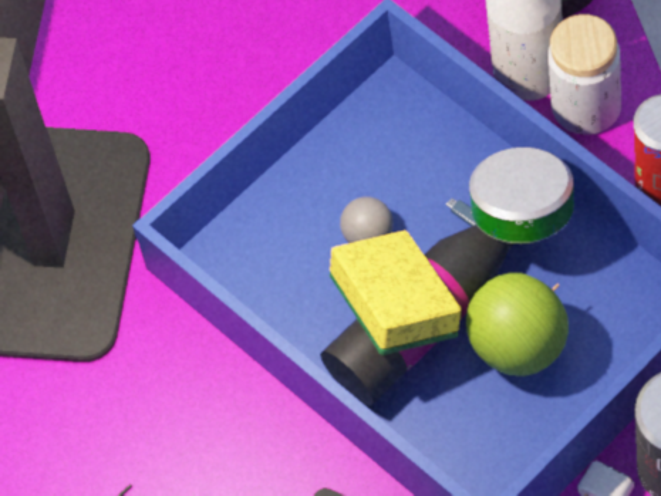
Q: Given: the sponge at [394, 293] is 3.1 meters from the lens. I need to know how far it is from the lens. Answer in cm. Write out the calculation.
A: Distance from the camera = 310.0 cm (given)
Answer: 310.0 cm
